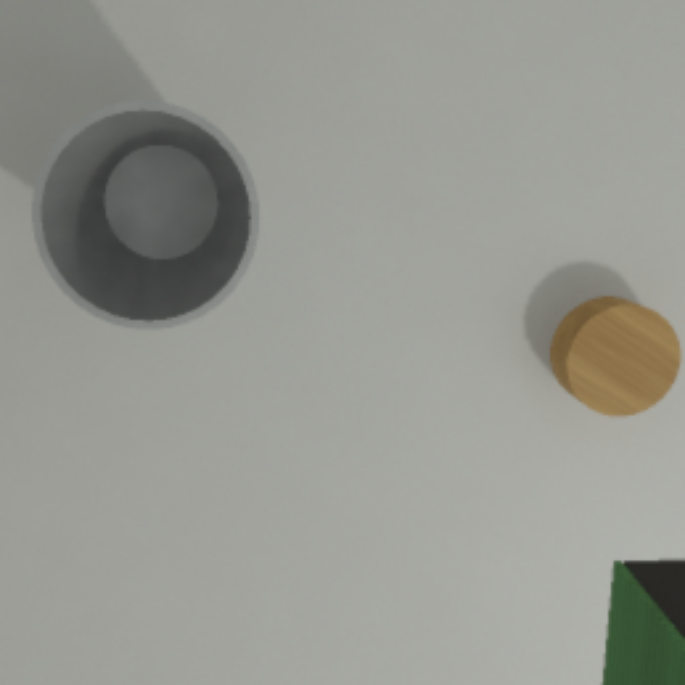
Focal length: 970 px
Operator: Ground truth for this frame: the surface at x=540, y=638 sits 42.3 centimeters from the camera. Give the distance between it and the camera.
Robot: 42.3 centimeters
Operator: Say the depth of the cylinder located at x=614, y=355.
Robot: 37.9 centimeters
